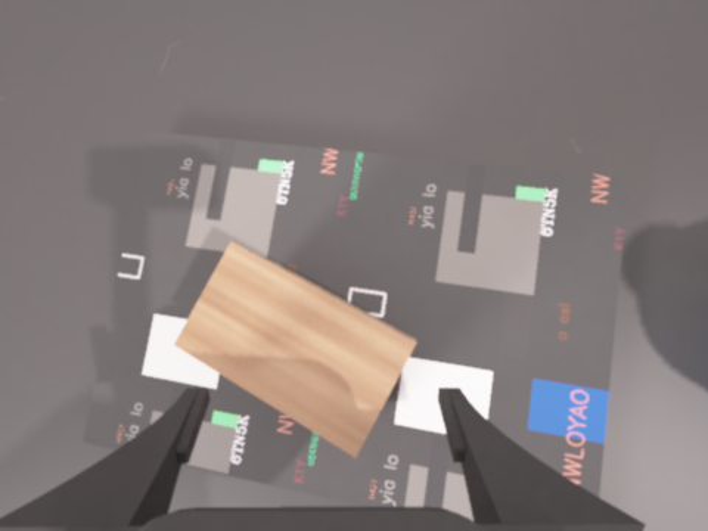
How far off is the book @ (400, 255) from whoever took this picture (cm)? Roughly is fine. 18
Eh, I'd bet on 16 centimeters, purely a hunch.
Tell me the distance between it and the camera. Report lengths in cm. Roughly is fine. 18
